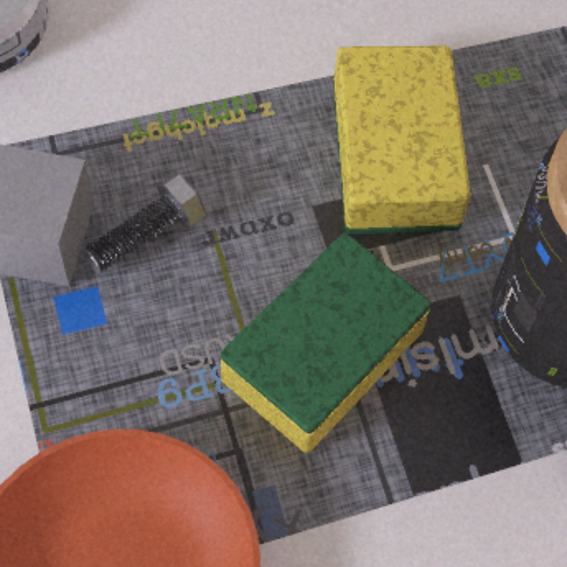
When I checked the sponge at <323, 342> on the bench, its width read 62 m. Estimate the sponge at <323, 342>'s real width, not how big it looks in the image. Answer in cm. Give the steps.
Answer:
62 m can't be right, so I'll go by the picture.
Distance from the camera ≈ 66.8 cm
Edge pixels: (279, 297), (372, 384)
Apparent size = √((372 − 279)² + (384 − 297)²) = 127 px
Focal length ≈ 1370 px
Actual size = distance from the camera × apparent size / focal length = 66.8 × 127 / 1370 = 6.2 cm
